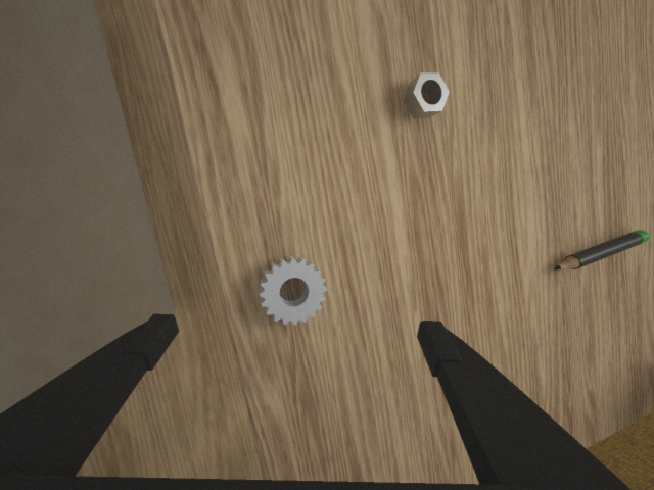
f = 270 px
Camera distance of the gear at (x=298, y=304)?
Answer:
132 mm
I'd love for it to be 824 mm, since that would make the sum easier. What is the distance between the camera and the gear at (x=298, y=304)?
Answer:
132 mm
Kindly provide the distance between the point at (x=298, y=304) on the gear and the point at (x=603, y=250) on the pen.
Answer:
216 mm
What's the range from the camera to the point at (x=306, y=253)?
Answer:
139 mm
